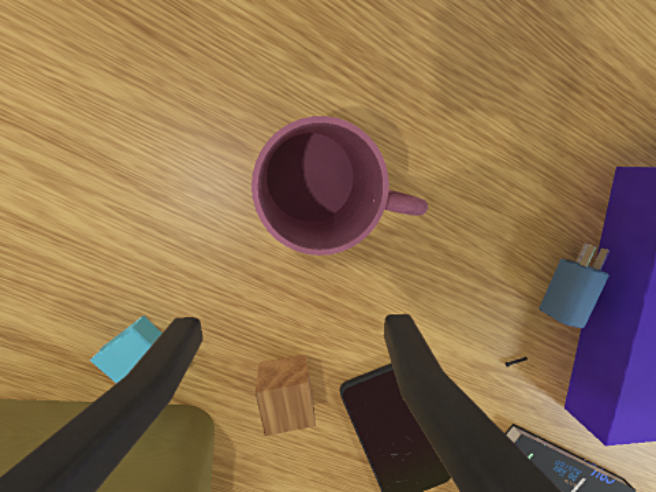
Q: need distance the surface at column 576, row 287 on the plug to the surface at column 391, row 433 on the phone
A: 199 millimetres
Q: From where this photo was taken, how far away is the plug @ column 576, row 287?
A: 273 millimetres
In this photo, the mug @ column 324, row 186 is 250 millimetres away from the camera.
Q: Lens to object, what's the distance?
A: 250 millimetres
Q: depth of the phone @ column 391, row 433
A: 309 millimetres
